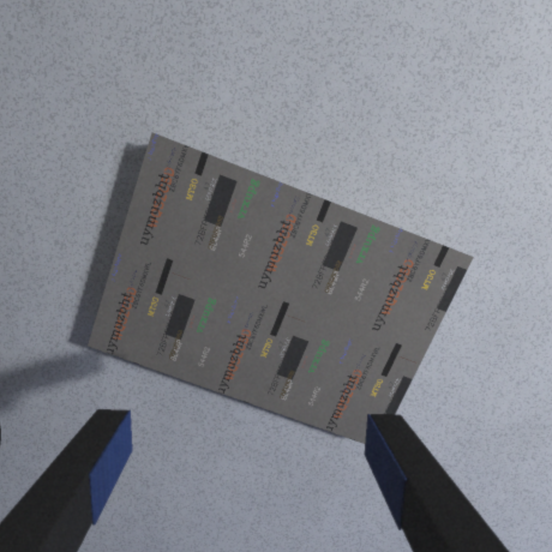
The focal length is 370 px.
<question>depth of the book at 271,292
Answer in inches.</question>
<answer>9.5</answer>
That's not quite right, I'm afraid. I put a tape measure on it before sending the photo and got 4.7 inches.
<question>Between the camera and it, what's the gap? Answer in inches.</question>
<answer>4.7</answer>
